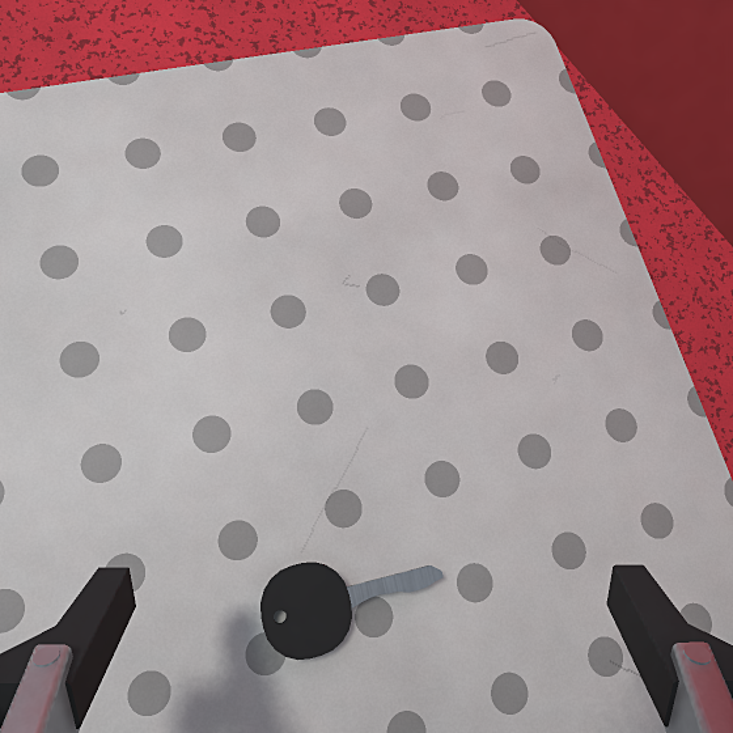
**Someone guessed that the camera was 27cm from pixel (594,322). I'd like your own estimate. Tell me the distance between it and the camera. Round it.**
about 24cm

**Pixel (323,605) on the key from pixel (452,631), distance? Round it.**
about 4cm

